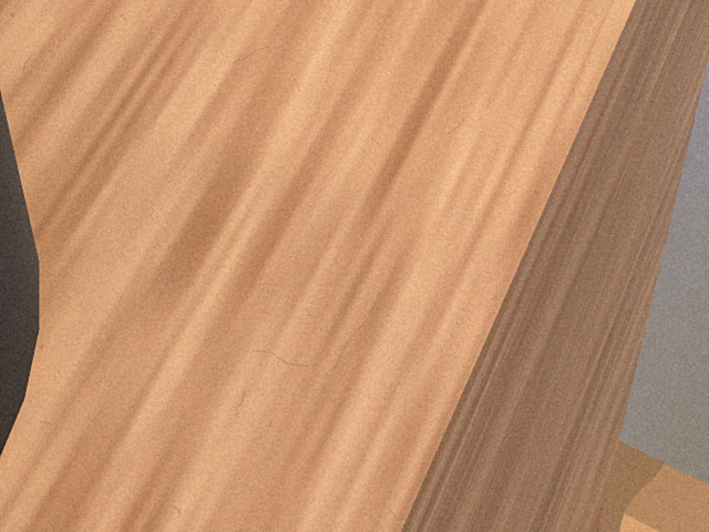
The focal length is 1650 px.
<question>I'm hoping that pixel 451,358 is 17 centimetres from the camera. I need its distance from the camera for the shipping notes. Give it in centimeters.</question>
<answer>28.2 cm</answer>
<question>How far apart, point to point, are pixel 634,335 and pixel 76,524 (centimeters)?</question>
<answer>40.6 cm</answer>
